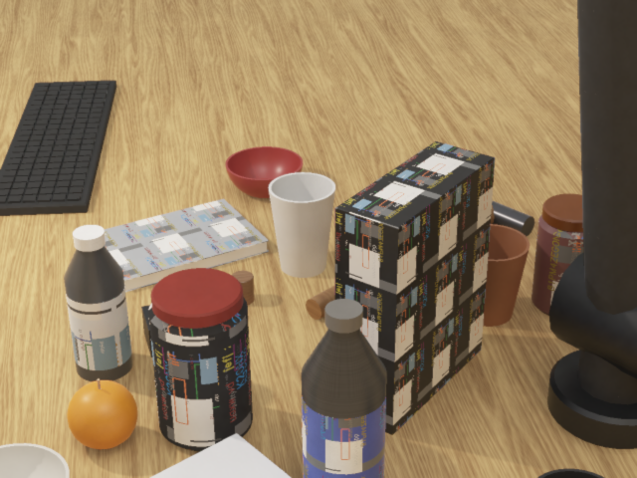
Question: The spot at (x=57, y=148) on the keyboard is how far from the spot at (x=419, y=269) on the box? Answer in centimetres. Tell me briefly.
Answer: 75.8 cm

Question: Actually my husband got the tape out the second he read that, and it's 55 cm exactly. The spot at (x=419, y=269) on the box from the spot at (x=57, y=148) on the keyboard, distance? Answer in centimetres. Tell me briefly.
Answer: Straight line: 55 cm.

